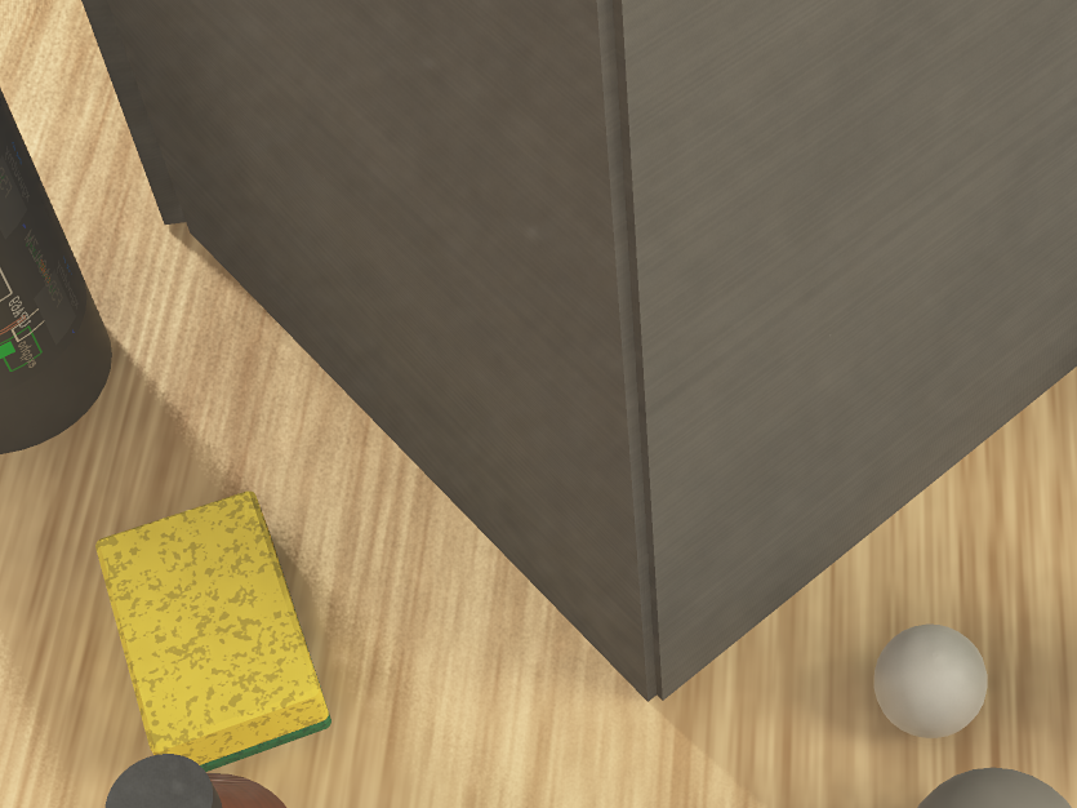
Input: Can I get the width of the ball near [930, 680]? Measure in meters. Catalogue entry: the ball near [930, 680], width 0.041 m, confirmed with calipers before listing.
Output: 0.041 m
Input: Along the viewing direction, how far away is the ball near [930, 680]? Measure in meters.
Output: around 0.703 m
